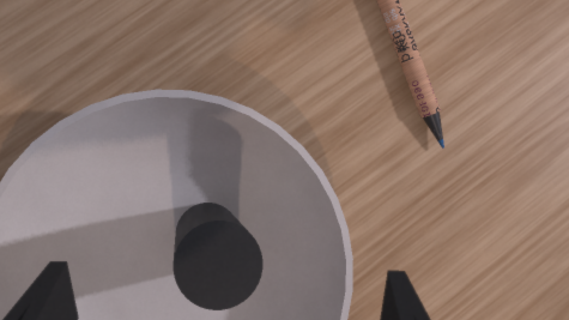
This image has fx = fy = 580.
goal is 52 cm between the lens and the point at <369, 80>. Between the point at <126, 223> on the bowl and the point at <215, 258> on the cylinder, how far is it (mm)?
Just about 85 millimeters.
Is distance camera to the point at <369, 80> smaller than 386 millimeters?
yes
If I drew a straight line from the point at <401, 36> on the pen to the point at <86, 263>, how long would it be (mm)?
Around 175 millimeters, point to point.
